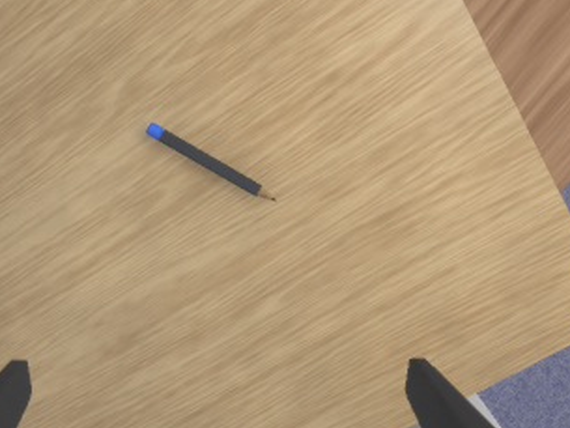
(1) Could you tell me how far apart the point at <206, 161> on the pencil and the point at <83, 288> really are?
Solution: Approximately 117mm
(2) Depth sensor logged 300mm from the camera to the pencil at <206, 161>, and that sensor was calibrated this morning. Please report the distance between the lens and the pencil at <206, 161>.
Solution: 300mm
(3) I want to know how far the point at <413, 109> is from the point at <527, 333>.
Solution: Approximately 171mm
